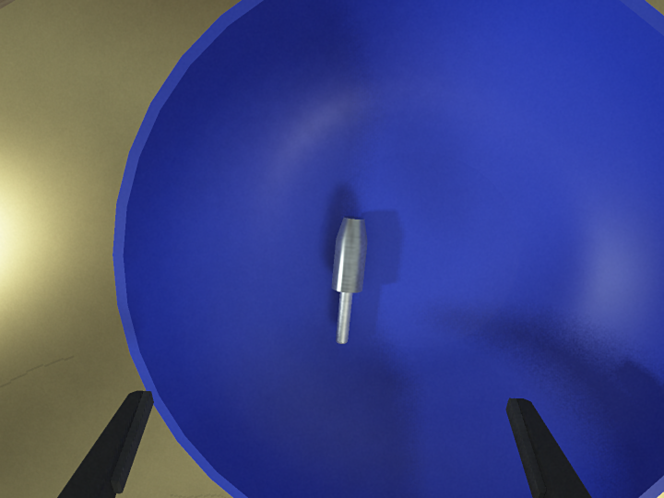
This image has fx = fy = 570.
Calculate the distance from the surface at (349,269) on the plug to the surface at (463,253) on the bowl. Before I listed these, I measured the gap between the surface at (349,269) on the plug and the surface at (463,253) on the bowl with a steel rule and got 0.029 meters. The surface at (349,269) on the plug and the surface at (463,253) on the bowl are 0.029 meters apart.
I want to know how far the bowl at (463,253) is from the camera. The bowl at (463,253) sits 0.141 meters from the camera.
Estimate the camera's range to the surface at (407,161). Seen from the camera, the surface at (407,161) lies at a depth of 0.14 meters.
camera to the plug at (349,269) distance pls Relative to the camera, the plug at (349,269) sits at a depth of 0.138 meters.
